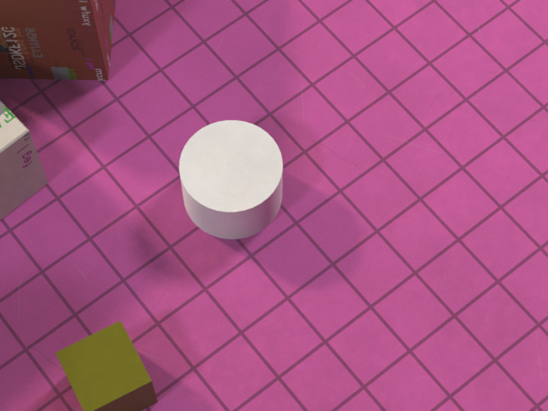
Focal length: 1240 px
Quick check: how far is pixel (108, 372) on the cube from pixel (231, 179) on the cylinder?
Approximately 0.103 metres.
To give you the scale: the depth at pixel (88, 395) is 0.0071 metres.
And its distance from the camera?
About 0.51 metres, going by the photo. Is 0.0071 metres a typo?
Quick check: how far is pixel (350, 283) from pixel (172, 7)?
Approximately 0.173 metres.
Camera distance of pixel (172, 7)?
Approximately 0.629 metres.
